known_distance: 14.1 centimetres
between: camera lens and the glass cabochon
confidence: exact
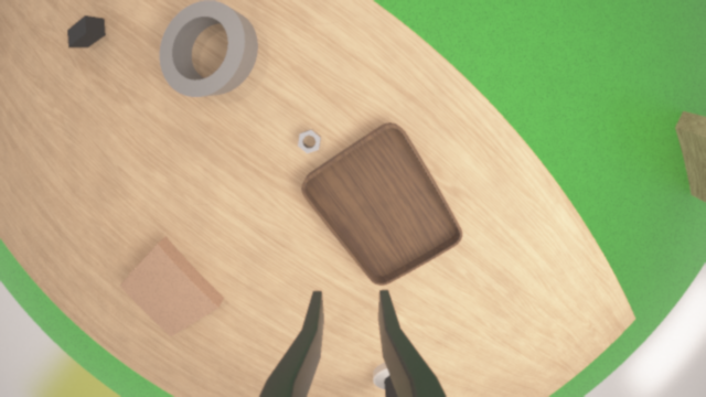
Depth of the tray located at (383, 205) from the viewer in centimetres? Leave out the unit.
38.6

